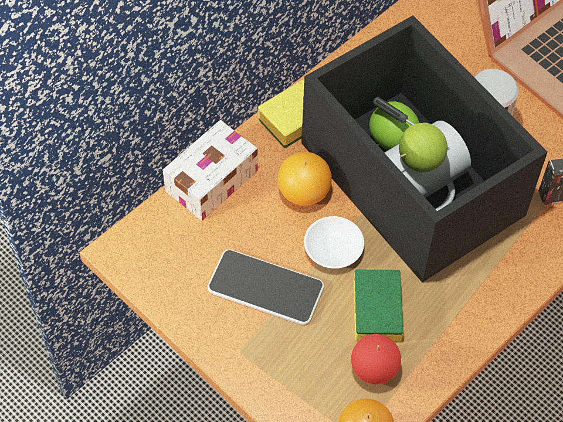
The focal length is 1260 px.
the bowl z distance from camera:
187 centimeters
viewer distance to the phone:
182 centimeters
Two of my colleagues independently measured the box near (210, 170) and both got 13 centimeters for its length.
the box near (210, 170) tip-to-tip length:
13 centimeters
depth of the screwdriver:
178 centimeters
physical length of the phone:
15 centimeters
